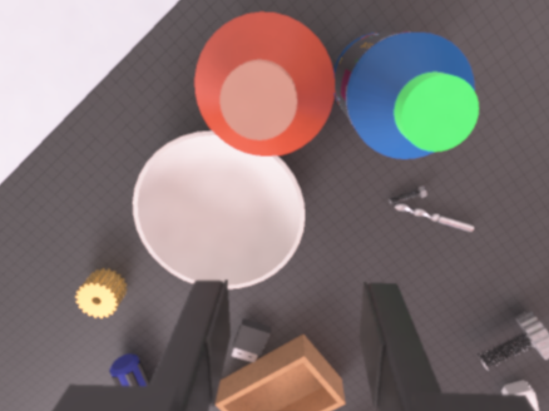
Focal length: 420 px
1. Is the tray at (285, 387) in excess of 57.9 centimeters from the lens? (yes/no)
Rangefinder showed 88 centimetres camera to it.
Yes.
